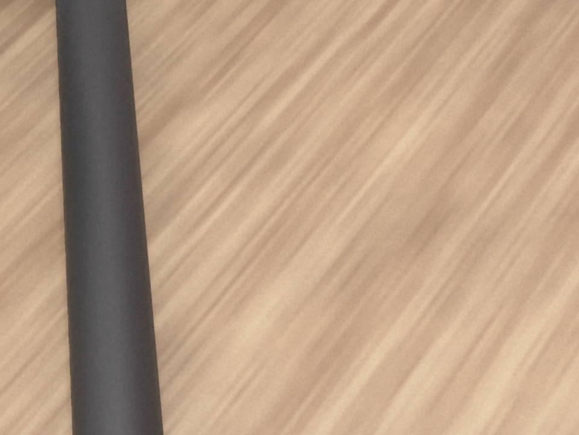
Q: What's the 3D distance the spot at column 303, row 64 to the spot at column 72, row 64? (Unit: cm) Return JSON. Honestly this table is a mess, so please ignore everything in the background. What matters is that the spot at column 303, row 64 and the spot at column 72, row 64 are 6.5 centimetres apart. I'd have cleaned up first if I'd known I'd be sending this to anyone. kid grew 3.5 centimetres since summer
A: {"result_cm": 6.5}
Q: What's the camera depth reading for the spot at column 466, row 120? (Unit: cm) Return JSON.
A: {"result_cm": 42.3}
